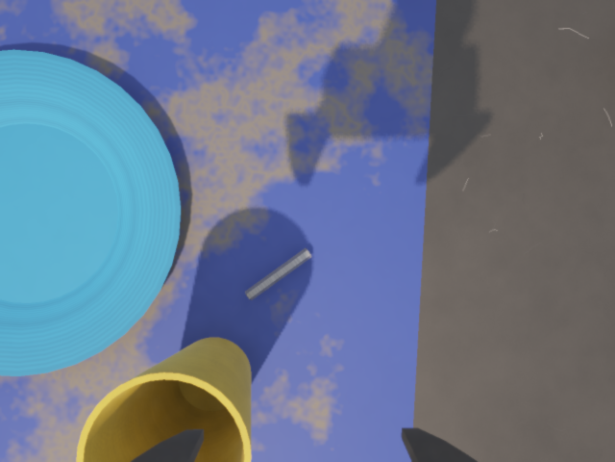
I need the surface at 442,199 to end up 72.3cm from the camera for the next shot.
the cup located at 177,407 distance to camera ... 25.5cm
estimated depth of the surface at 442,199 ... 28.1cm
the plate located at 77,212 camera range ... 26.7cm
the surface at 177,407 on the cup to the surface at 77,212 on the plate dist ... 15.2cm
